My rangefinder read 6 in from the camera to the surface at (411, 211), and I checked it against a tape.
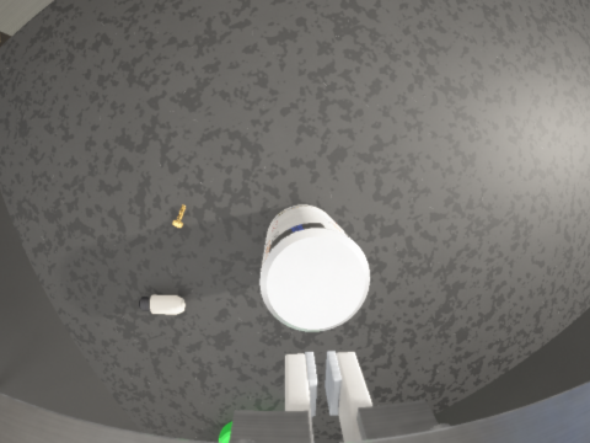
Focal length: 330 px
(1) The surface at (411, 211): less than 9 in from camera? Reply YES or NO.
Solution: YES
